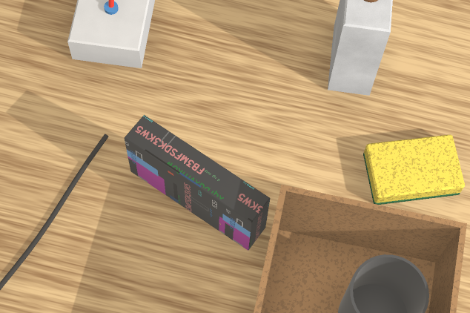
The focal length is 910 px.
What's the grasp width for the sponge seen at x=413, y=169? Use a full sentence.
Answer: In reality, the sponge seen at x=413, y=169 is 7.4 centimetres wide.
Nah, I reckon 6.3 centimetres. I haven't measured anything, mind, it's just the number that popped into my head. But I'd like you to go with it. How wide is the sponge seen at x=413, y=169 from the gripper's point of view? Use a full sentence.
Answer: In reality, the sponge seen at x=413, y=169 is 7.4 centimetres wide.
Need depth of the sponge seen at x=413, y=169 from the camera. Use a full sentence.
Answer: The sponge seen at x=413, y=169 sits 108.7 centimetres from the camera.
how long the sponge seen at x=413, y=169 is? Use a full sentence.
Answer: Along its longest axis, the sponge seen at x=413, y=169 measures 11.2 centimetres.
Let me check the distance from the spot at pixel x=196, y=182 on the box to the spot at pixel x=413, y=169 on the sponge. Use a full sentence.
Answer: The Euclidean distance from the spot at pixel x=196, y=182 on the box to the spot at pixel x=413, y=169 on the sponge measures 26.7 centimetres.
